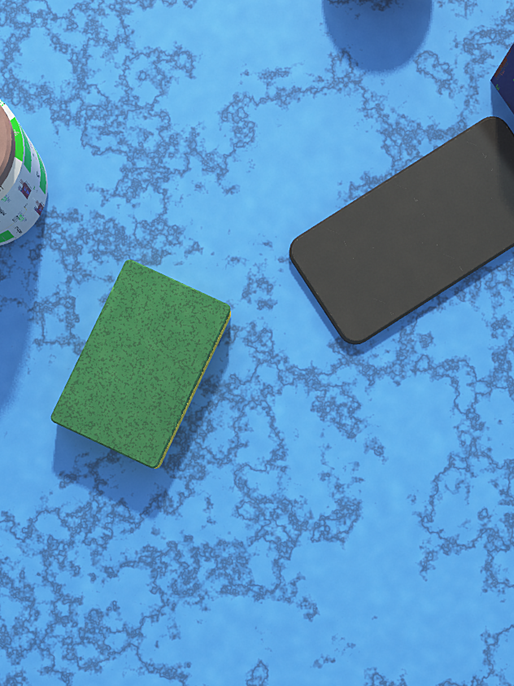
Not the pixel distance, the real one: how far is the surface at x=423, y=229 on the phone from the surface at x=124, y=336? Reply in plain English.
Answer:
Straight-line distance, the surface at x=423, y=229 on the phone to the surface at x=124, y=336: 19.7 cm.
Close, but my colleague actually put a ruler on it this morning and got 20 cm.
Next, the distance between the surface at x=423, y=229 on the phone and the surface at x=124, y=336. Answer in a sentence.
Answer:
The segment joining the surface at x=423, y=229 on the phone and the surface at x=124, y=336 has a length of 20 cm.
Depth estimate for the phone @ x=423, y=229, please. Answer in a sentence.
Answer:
The camera sees the phone @ x=423, y=229 at a depth of 73.9 cm.
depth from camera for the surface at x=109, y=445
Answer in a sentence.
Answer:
The camera sees the surface at x=109, y=445 at a depth of 70.1 cm.
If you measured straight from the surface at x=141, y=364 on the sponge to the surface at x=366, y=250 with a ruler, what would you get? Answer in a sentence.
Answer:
Taking depth into account, the surface at x=141, y=364 on the sponge and the surface at x=366, y=250 are 15.9 cm apart.
